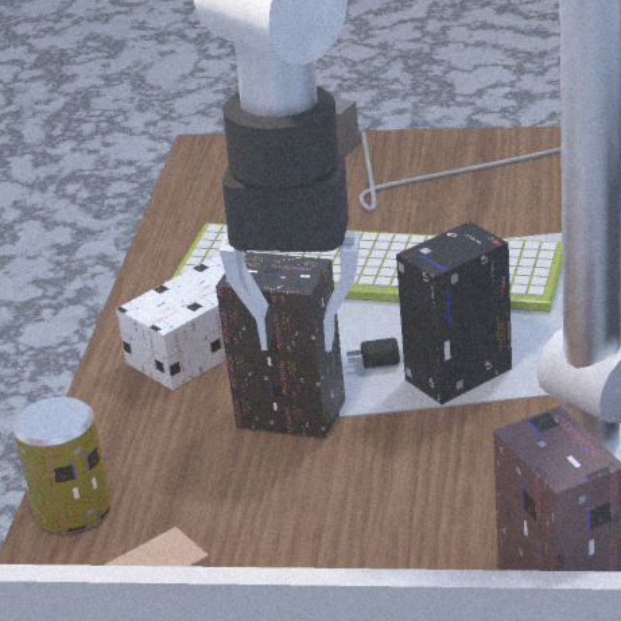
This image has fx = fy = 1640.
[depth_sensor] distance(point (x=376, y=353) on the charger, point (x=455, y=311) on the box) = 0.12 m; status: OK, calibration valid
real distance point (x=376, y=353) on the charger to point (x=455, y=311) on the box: 0.12 m
